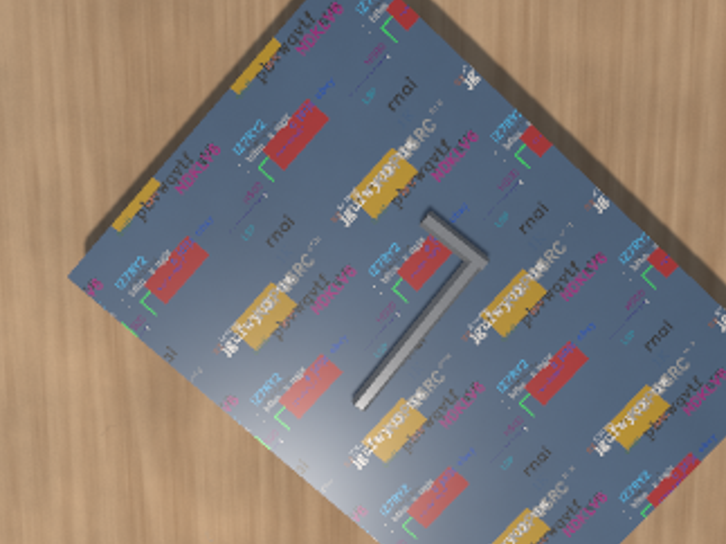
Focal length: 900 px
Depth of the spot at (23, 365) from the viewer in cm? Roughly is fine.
Around 38 cm
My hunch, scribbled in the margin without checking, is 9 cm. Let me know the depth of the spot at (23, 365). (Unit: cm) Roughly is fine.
Around 38 cm
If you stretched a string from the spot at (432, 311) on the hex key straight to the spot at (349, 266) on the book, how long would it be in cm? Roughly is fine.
Around 4 cm
